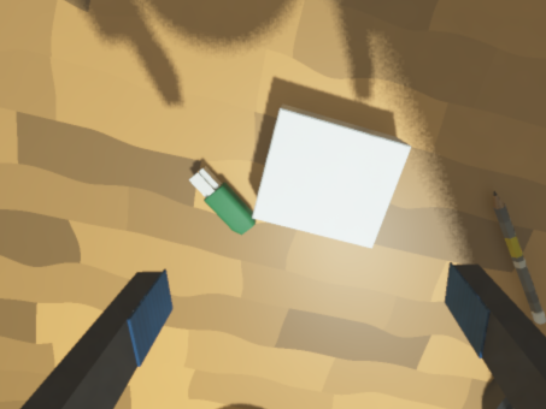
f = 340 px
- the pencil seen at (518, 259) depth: 21.7 centimeters
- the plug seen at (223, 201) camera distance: 21.4 centimeters
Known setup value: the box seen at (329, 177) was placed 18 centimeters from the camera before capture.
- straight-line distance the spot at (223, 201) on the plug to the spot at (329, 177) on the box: 6.7 centimeters
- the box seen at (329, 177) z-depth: 18 centimeters
